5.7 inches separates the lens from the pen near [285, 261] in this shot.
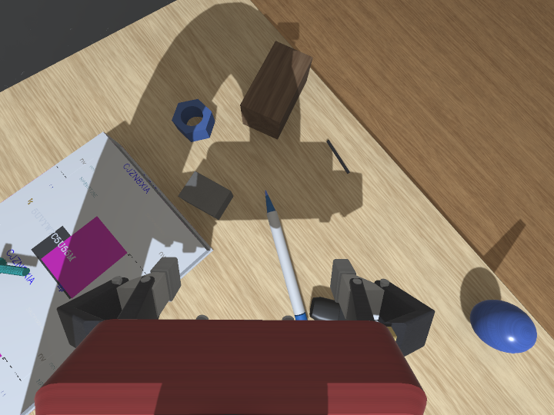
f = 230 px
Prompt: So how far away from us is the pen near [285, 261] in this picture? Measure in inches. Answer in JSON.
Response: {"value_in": 5.7}

